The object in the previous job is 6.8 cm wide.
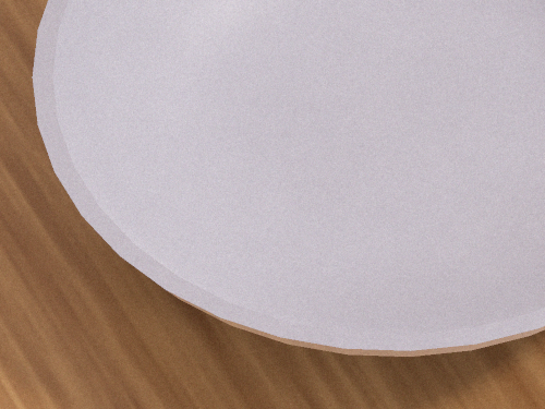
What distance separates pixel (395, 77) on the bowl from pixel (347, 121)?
1.1 cm.
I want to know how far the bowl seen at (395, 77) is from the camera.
86 cm.
